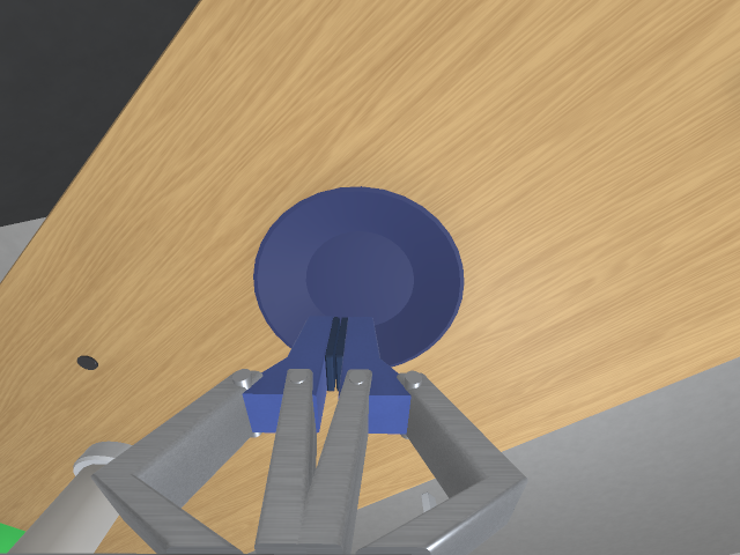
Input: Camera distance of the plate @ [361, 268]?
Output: The camera is 8.5 in from the plate @ [361, 268].
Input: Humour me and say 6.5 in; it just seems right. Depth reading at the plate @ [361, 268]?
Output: It's roughly 8.5 in from the lens.
